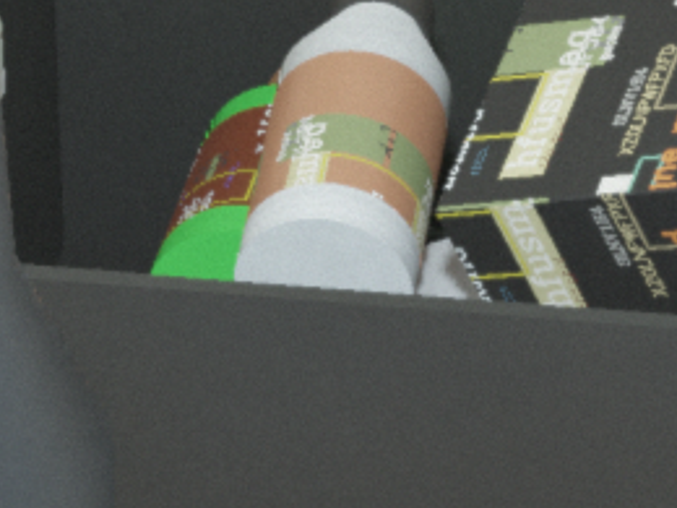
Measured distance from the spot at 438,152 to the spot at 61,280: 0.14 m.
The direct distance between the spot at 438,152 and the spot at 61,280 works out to 0.14 m.
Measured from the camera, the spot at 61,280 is 1.55 m away.
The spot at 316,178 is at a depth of 1.62 m.
